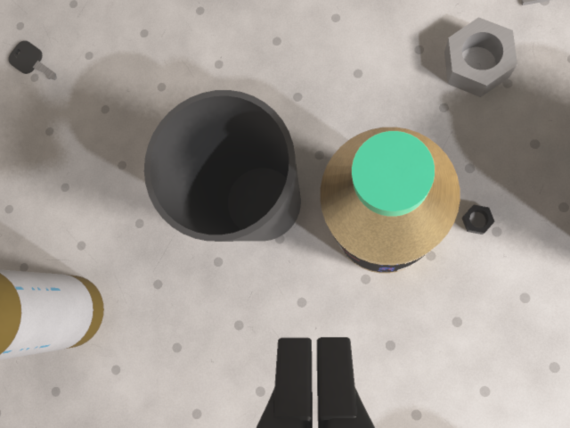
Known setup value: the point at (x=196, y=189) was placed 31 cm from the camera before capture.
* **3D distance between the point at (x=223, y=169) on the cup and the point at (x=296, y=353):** 23.2 cm.
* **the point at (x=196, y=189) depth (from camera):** 31 cm.
